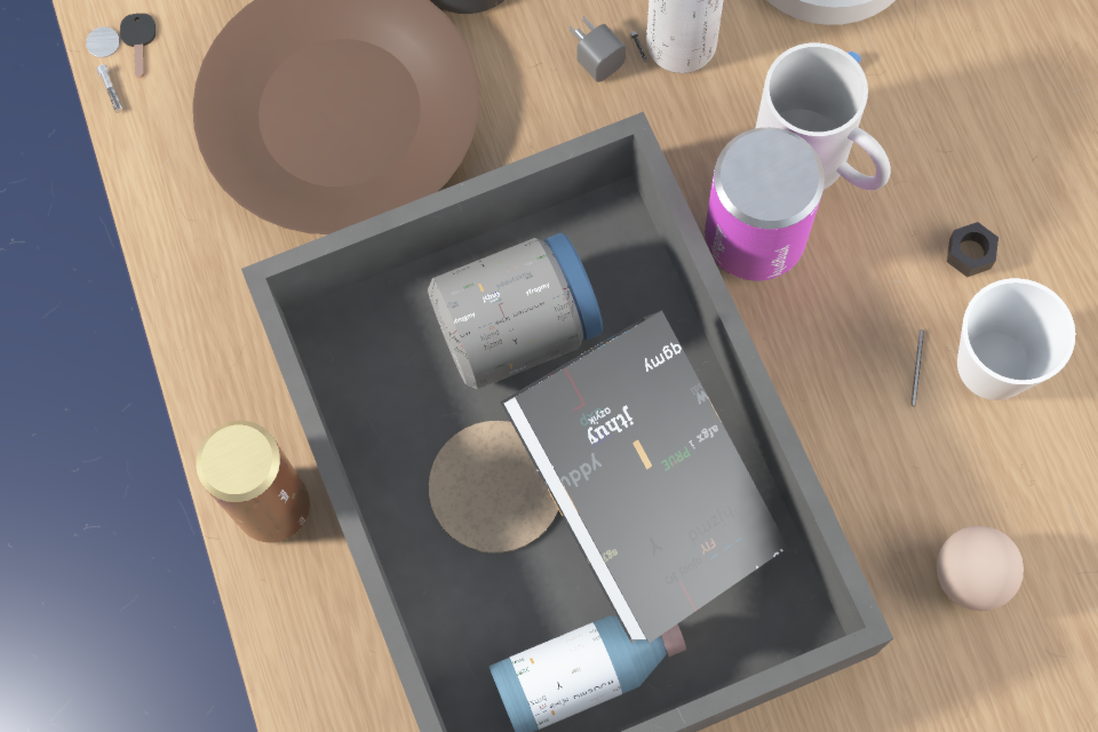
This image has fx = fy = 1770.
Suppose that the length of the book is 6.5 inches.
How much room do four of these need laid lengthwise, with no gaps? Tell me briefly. That would be 26 inches.
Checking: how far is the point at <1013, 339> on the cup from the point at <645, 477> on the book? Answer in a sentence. The vector from the point at <1013, 339> on the cup to the point at <645, 477> on the book has a length of 10.9 inches.
